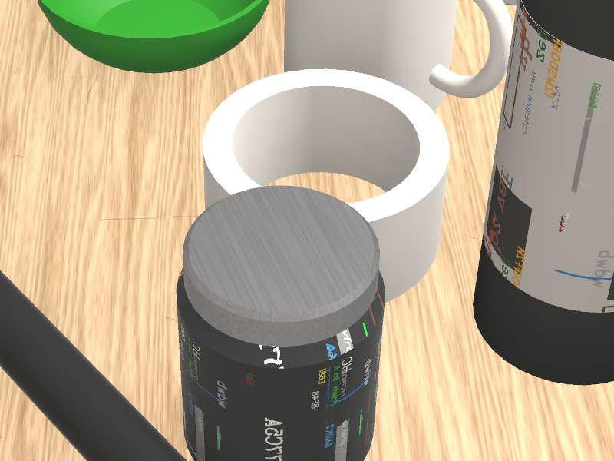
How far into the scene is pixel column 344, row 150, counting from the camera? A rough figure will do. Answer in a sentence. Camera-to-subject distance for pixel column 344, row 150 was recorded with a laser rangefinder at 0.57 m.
The range from the camera to pixel column 344, row 150 is 0.57 m.
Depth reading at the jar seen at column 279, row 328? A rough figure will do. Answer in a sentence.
Seen from the camera, the jar seen at column 279, row 328 lies at a depth of 0.4 m.
